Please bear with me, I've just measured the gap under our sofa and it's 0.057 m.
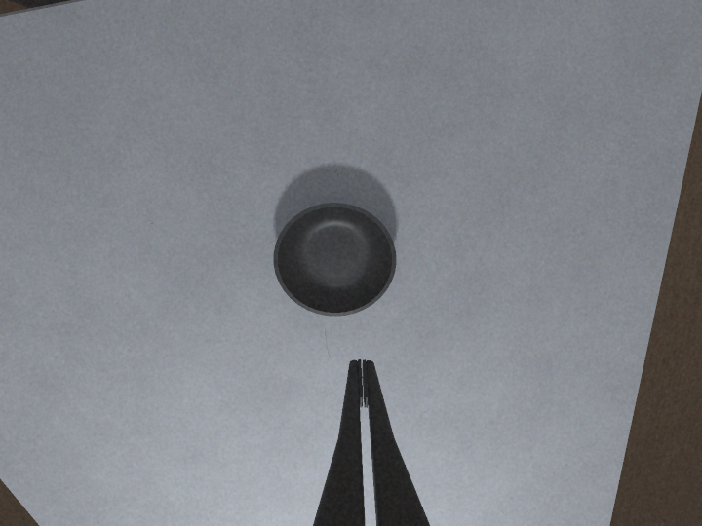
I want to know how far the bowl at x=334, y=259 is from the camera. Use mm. about 256mm
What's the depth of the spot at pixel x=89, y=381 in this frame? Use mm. about 298mm
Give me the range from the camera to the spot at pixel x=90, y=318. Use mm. about 274mm
